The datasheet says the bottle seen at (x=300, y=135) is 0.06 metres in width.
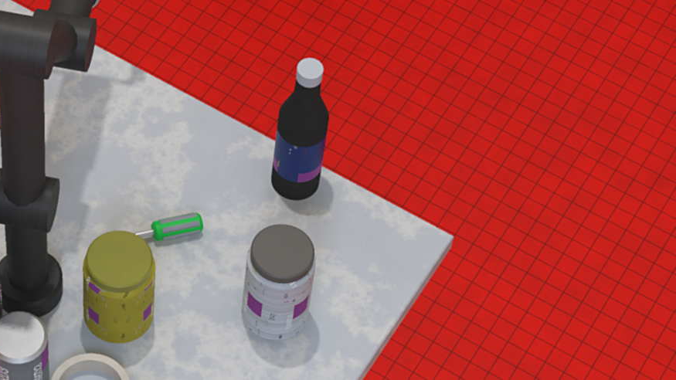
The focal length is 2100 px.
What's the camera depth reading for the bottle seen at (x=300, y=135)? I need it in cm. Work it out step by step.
Actual size = 6.0 cm, as given
Opposite edges: (277, 126), (326, 132)
Size in pixels = sqrt((326 - 277)^2 + (132 - 126)^2) = 49 px
Distance = focal length * actual size / size in pixels = 2100 * 6.0 / 49 = 257.1 cm
